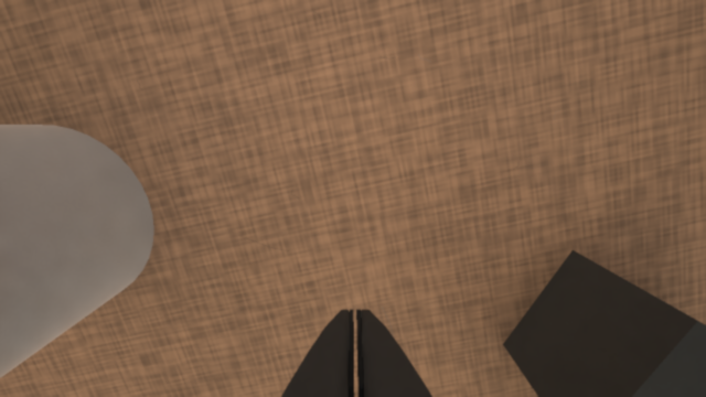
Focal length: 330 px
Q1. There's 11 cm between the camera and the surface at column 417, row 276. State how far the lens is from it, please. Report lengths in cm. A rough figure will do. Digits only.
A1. 11

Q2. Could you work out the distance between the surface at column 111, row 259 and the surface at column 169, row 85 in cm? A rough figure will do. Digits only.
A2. 5

